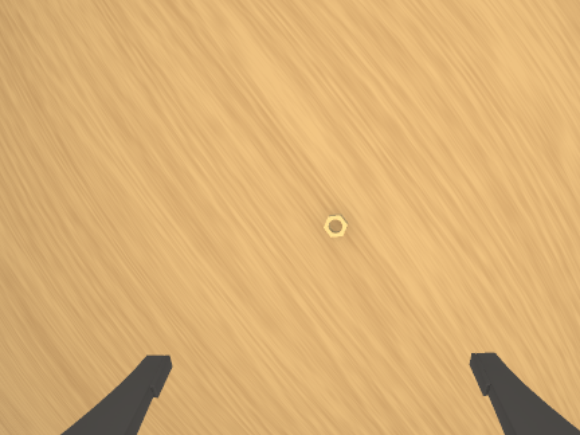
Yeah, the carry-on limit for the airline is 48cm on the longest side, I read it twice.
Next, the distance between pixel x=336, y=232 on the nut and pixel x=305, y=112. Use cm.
6cm.

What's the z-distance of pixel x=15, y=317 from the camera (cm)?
26cm.

